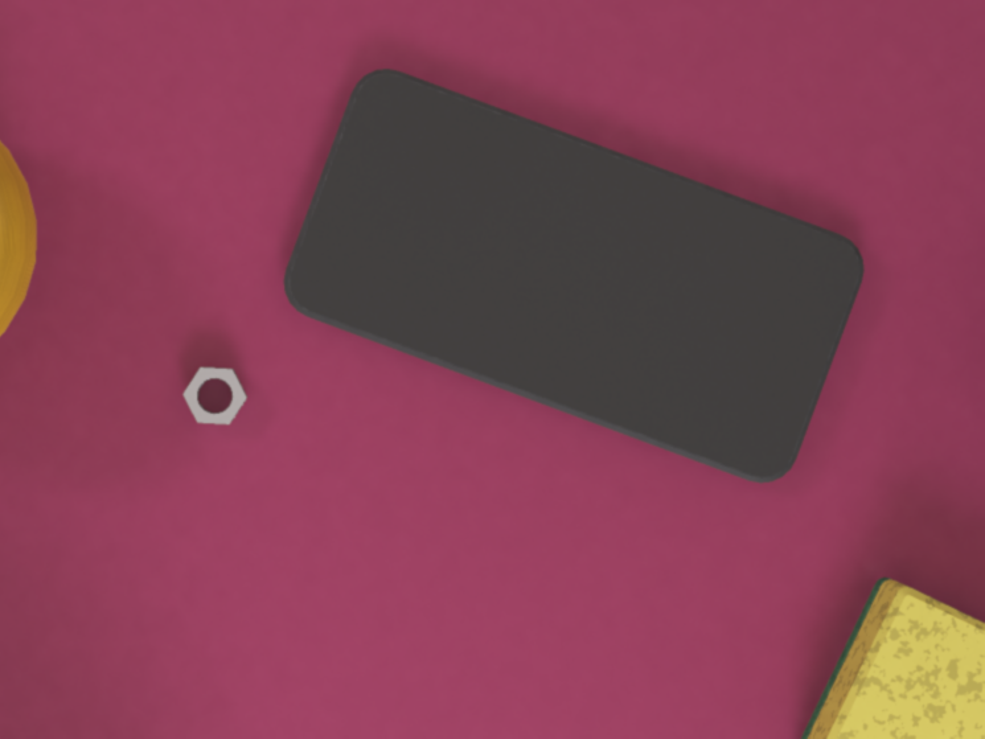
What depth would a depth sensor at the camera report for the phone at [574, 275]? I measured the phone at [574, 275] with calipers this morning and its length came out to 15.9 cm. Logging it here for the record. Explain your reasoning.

True size ≈ 15.9 cm (from the question)
Edges: (319, 181), (828, 369)
Apparent size = √((828 - 319)² + (369 - 181)²) = 543 px
Focal length ≈ 2170 px
Distance from the camera = focal length × true size / apparent size = 2170 × 15.9 / 543 = 63.5 cm
